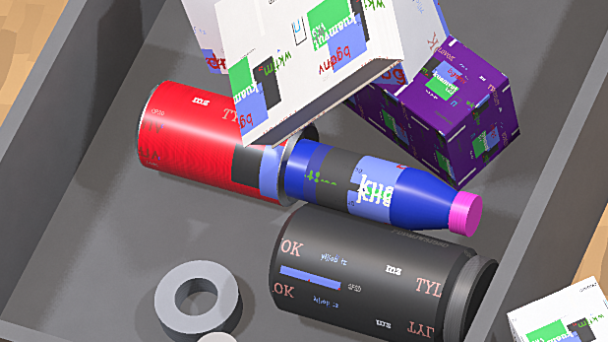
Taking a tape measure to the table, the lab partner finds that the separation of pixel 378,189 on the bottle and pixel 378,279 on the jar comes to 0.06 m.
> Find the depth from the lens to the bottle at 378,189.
about 2.75 m
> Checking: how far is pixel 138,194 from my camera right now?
about 2.88 m
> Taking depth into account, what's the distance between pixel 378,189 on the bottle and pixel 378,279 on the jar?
0.06 m
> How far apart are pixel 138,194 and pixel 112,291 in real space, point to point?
about 0.08 m
